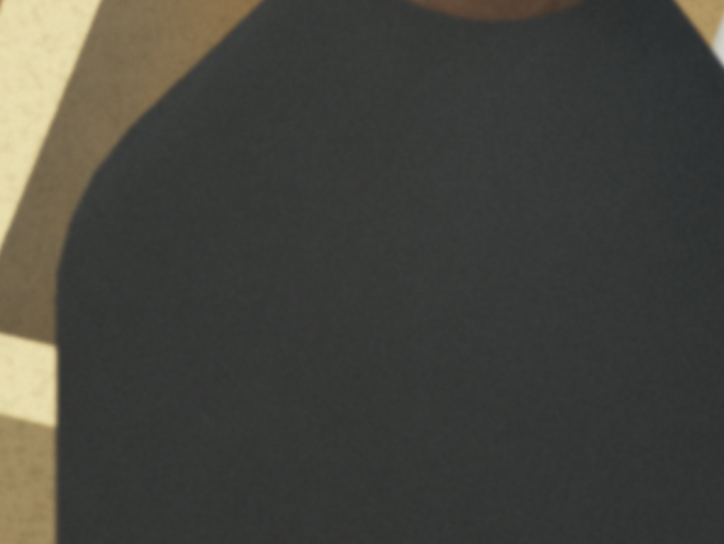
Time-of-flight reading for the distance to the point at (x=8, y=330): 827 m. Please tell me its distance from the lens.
That 827 m doesn't fit this picture. I'd estimate 827 millimeters.

